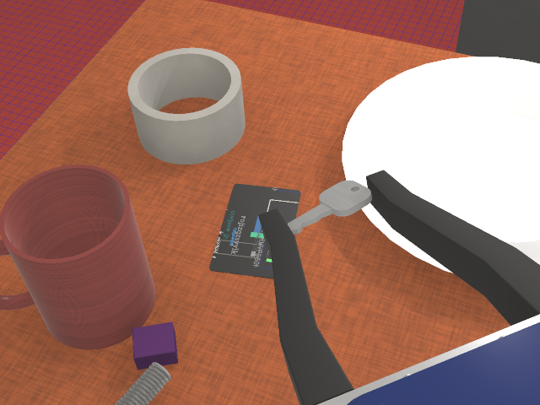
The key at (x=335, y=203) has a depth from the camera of 0.339 meters.
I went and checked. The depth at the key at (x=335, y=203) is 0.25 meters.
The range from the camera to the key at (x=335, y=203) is 0.25 meters.
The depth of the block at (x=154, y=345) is 0.352 meters.
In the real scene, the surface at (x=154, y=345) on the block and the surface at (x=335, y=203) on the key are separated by 0.145 meters, point to point.
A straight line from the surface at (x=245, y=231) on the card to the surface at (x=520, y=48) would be 0.998 meters long.
